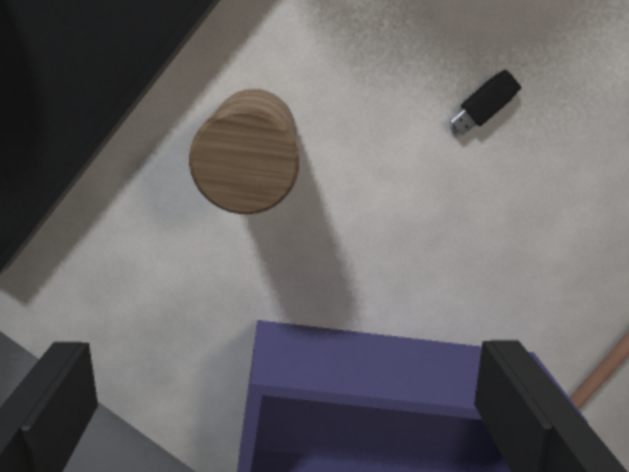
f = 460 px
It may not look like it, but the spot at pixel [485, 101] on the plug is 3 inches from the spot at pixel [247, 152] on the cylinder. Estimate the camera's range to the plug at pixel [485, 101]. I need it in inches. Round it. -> 5 inches
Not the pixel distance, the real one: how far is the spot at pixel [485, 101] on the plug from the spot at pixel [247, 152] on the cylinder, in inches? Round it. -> 3 inches
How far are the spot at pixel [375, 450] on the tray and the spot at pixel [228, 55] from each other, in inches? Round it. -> 6 inches
